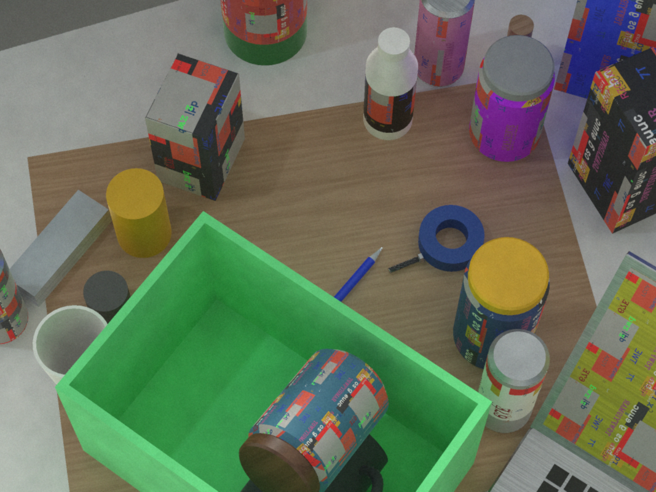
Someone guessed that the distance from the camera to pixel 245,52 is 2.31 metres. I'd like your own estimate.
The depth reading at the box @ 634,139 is 1.38 metres.
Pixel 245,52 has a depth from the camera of 1.59 metres.
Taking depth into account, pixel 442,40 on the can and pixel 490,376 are 0.36 metres apart.
